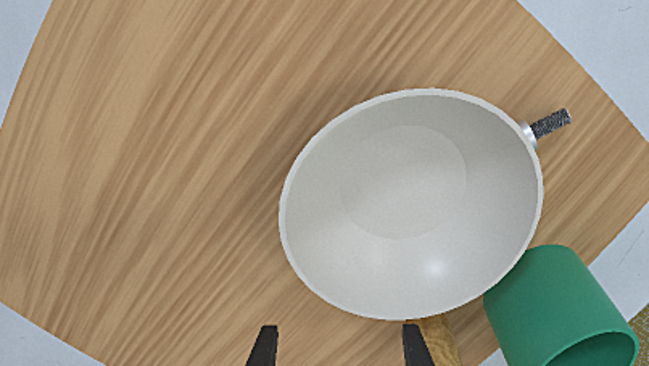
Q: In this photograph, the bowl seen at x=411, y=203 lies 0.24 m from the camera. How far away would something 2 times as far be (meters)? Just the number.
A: 0.48
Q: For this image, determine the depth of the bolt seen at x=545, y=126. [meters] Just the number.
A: 0.213
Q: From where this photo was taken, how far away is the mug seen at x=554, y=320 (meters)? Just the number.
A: 0.214
